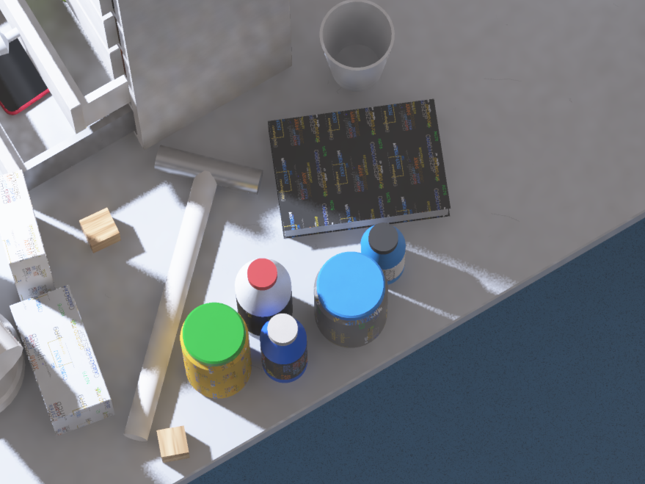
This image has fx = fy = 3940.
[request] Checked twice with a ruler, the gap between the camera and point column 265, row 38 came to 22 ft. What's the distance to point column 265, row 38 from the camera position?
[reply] 22 ft
